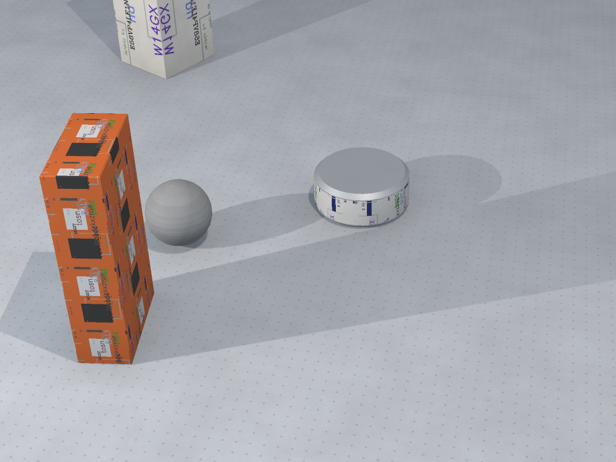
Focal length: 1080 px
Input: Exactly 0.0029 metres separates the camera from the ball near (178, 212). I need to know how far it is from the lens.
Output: 0.0029 metres can't be right. It looks like about 0.894 metres.
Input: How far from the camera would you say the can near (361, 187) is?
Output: approx. 0.933 metres
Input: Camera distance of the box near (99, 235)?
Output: approx. 0.743 metres
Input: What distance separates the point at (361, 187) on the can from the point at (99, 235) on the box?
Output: approx. 0.271 metres
